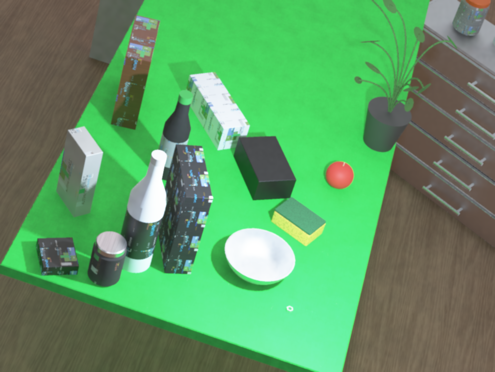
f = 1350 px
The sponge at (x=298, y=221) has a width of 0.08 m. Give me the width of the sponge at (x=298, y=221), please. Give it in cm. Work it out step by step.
Actual size: about 8.0 cm (given)
So the width is 8.0 cm.
